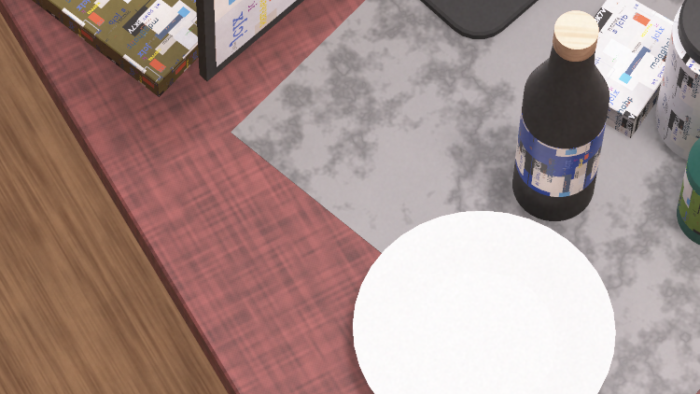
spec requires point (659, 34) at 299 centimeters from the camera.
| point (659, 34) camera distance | 262 centimeters |
